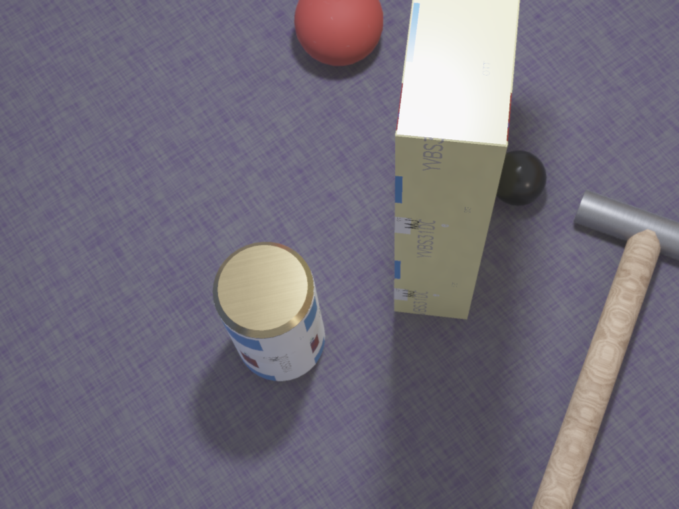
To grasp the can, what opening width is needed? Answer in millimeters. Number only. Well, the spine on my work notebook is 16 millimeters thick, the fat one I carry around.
62
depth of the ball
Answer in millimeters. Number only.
759
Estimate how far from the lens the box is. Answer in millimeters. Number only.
507
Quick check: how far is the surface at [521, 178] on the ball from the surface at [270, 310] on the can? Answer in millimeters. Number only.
232
